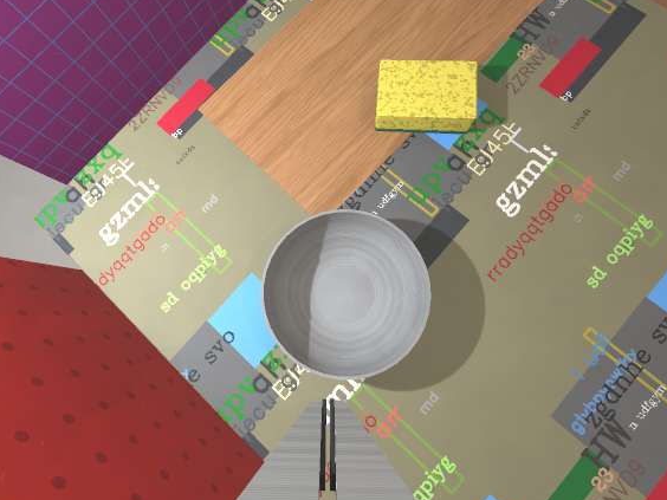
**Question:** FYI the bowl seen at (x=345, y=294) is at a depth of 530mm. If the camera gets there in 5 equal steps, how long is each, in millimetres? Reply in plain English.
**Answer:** That comes to 106 mm.

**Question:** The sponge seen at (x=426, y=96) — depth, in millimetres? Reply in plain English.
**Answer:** 530 mm from the camera.

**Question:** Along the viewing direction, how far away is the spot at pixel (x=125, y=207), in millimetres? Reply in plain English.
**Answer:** 575 mm.

